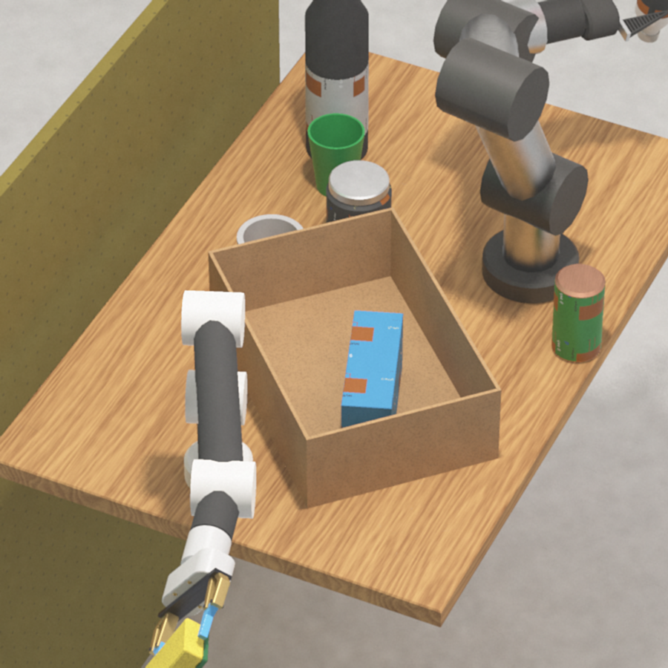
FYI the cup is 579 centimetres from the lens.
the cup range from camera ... 579 centimetres
